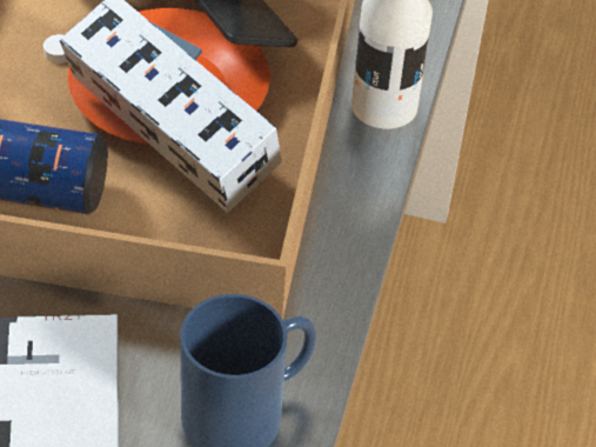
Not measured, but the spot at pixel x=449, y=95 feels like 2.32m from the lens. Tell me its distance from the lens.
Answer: 2.09m
